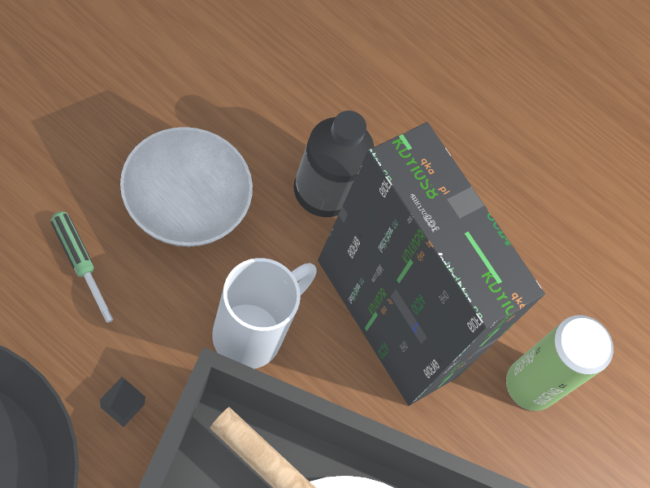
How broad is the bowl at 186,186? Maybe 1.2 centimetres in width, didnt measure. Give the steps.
Distance from the camera: about 101.5 cm
Edge pixels: (141, 141), (231, 231)
Size in the image = sqrt((231 - 141)^2 + (231 - 141)^2) = 127 px
Focal length: about 1060 px
Physical size = distance from the camera * size in the image / focal length = 101.5 * 127 / 1060 = 12.2 cm
